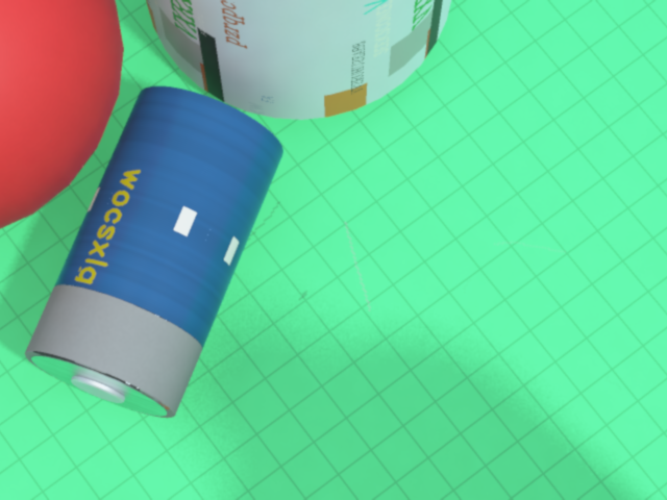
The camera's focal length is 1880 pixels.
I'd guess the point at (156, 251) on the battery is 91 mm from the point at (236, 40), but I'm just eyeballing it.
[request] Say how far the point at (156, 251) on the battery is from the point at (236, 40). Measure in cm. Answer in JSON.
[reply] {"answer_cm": 4.5}
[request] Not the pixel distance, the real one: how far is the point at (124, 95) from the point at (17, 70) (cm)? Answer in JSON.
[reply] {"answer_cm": 6.7}
